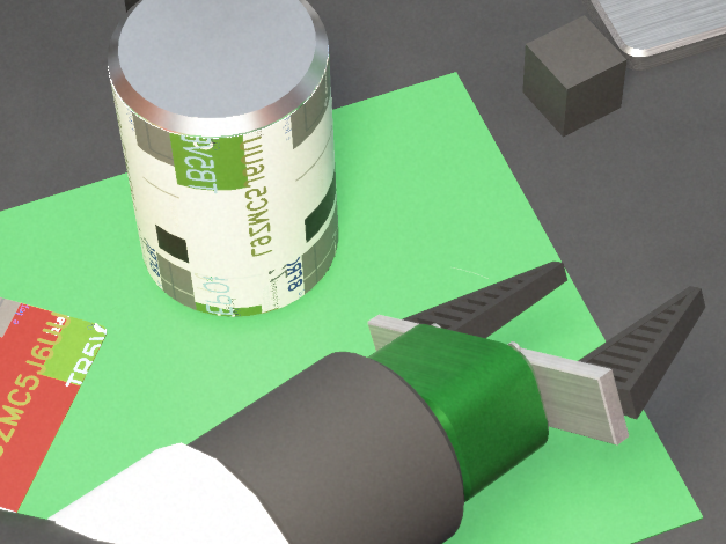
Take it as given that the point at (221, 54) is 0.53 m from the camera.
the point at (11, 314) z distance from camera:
0.587 m
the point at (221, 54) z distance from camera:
0.53 m
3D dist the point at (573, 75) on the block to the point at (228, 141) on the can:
0.134 m
